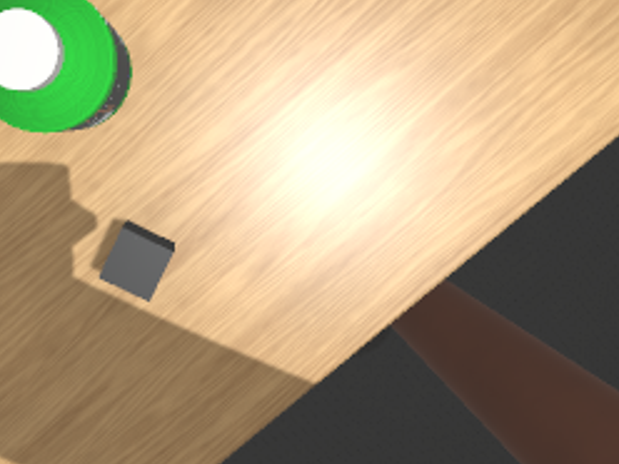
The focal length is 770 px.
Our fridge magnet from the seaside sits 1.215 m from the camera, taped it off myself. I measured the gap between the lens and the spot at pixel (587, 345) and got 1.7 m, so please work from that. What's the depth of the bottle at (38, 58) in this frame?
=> 0.318 m.
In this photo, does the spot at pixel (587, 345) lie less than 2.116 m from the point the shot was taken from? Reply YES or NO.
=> YES.
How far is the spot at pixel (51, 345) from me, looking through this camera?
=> 0.489 m.
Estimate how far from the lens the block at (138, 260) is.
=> 0.455 m.
